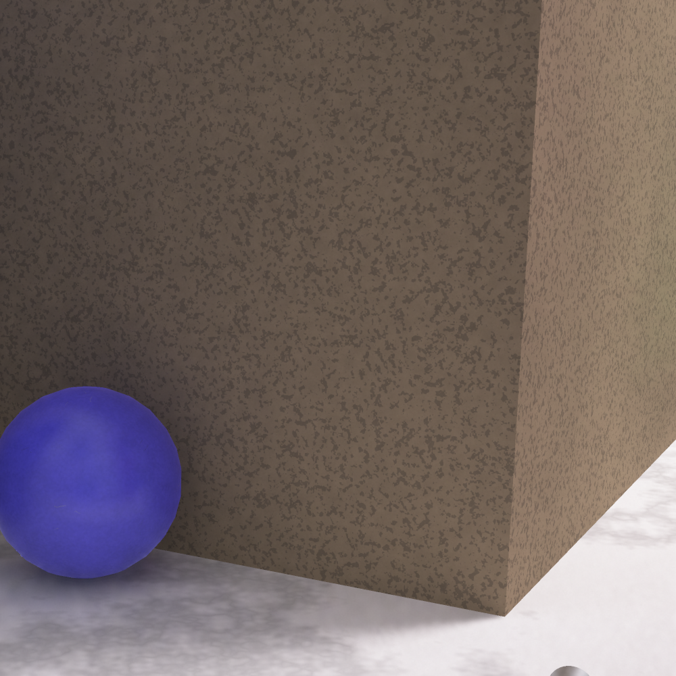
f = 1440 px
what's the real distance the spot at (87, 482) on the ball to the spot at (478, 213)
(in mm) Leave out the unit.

99

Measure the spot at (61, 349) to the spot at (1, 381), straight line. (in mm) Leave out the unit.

21

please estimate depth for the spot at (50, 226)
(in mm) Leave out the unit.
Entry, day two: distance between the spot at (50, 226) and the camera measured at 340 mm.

340

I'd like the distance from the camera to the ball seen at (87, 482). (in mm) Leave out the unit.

299

